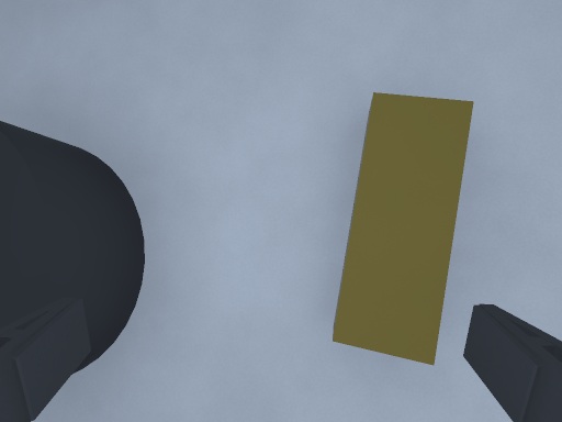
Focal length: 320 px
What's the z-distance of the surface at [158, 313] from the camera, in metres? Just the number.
0.14
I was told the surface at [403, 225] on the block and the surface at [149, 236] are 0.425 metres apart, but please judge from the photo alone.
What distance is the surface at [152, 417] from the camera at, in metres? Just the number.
0.137
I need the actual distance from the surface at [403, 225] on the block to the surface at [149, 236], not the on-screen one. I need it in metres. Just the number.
0.106
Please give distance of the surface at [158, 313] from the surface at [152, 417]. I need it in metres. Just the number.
0.043
